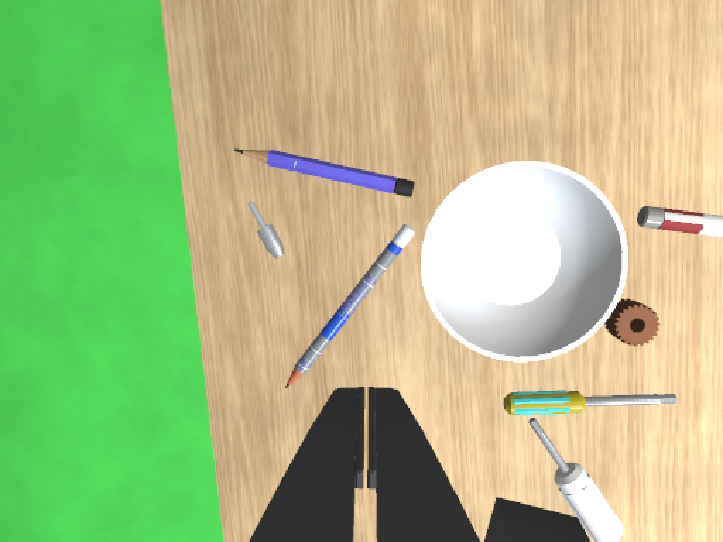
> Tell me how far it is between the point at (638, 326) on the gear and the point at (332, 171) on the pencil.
approx 8 inches
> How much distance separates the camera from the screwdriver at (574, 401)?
I'd say 12 inches.
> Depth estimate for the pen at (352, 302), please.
About 12 inches from the camera.
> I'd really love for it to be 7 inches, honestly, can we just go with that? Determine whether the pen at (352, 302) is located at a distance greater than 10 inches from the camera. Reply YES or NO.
YES
